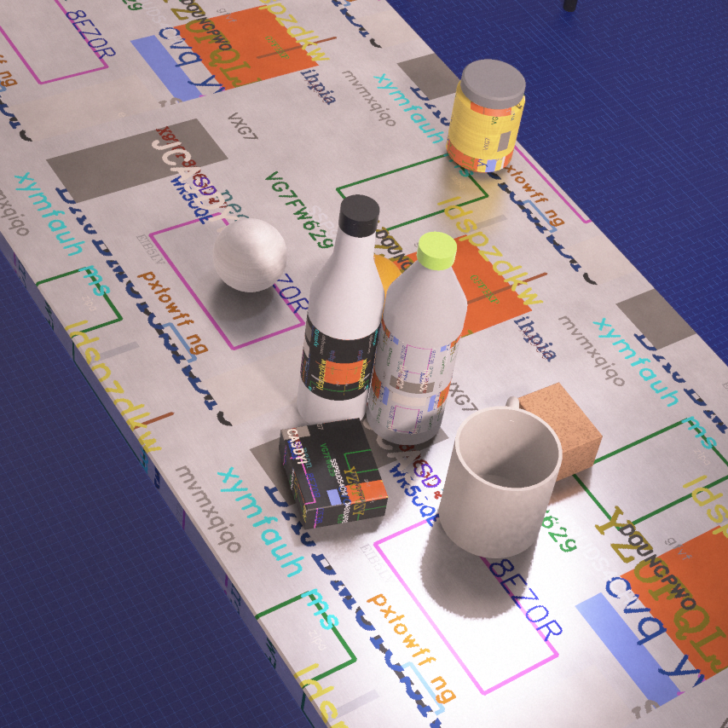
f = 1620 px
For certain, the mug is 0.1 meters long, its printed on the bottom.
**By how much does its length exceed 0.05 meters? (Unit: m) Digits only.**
0.05

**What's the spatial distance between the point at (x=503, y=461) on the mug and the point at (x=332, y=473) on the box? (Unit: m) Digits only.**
0.12

